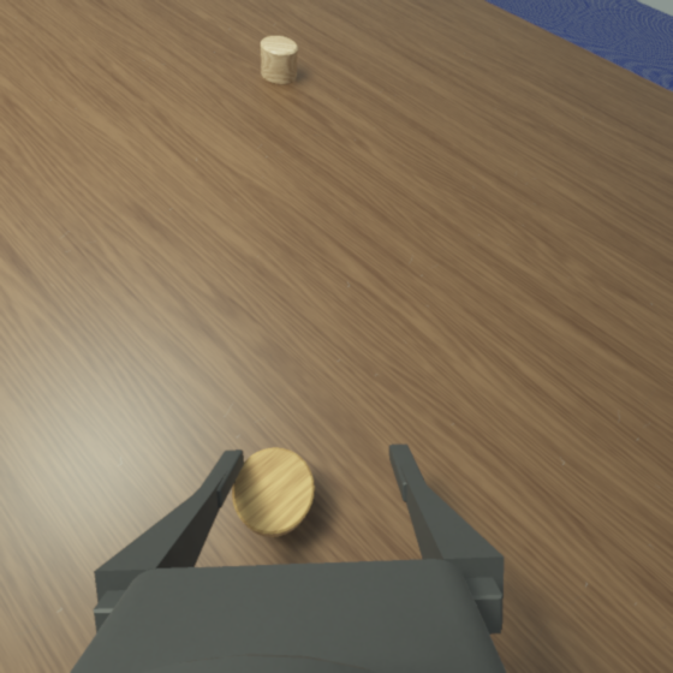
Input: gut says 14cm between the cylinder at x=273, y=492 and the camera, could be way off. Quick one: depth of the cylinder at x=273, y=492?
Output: Approx. 16.1cm.
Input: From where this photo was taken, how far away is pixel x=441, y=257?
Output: Approx. 27.8cm.
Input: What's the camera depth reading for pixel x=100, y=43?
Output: Approx. 36.3cm.
